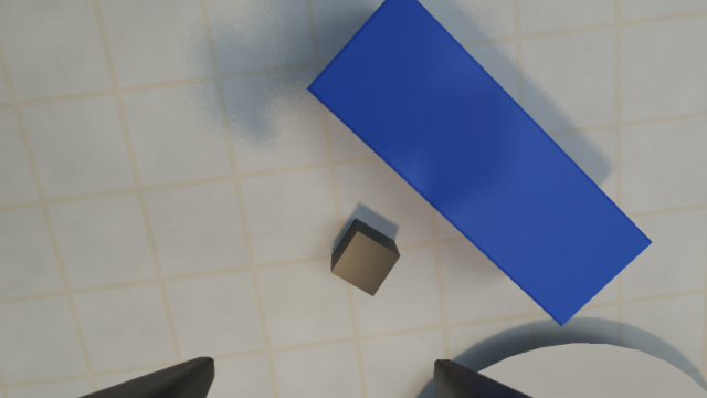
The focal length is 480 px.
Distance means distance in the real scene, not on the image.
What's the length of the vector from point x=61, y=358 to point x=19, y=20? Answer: 19.6 cm
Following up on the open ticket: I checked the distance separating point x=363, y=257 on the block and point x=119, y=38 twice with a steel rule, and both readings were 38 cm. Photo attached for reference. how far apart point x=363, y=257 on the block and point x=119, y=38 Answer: 38 cm
